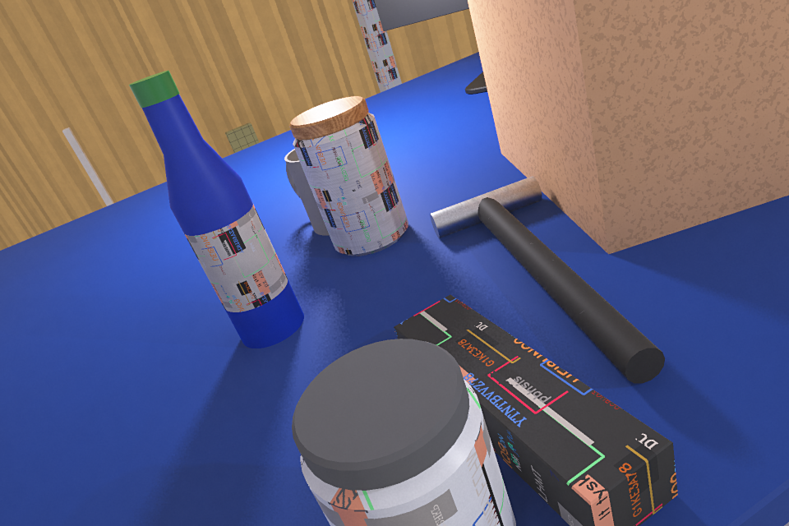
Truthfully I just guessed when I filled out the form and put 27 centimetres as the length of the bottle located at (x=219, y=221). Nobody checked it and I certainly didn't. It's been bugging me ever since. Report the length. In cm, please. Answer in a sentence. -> The overall length of the bottle located at (x=219, y=221) works out to 23.1 centimetres.
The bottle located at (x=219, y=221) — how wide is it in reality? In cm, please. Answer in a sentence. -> Measured across, the bottle located at (x=219, y=221) comes to 5.8 centimetres.
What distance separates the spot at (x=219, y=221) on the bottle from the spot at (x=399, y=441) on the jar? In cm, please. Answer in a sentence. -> Going straight from the spot at (x=219, y=221) on the bottle to the spot at (x=399, y=441) on the jar covers 28.3 centimetres.
